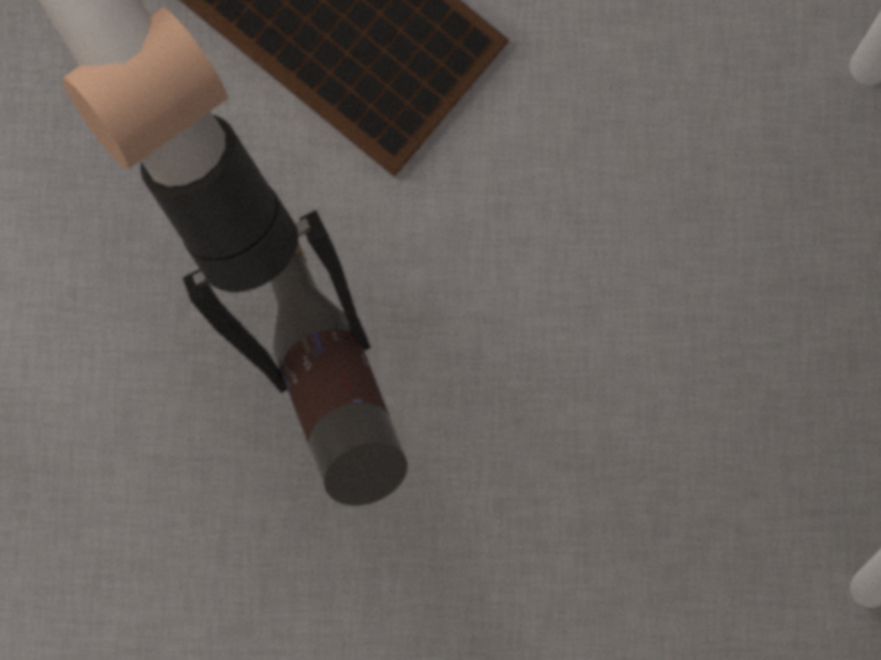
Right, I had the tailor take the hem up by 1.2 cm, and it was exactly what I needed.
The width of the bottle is 6 cm.
